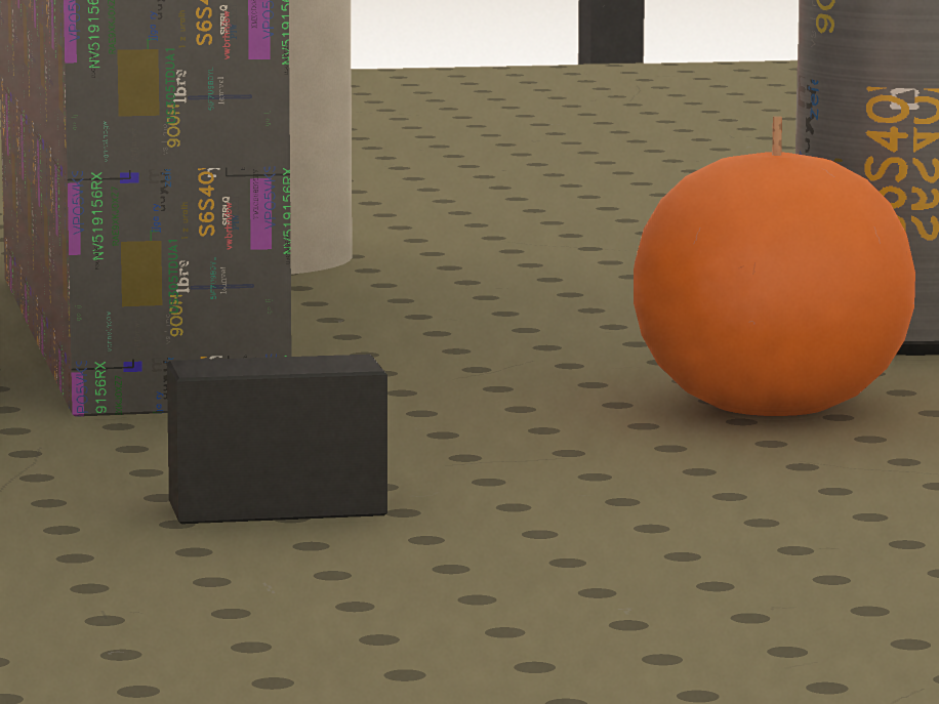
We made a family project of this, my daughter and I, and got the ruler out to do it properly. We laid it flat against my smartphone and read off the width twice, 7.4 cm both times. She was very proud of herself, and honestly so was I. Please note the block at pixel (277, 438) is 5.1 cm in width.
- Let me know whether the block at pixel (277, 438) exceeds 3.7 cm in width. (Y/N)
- Y.
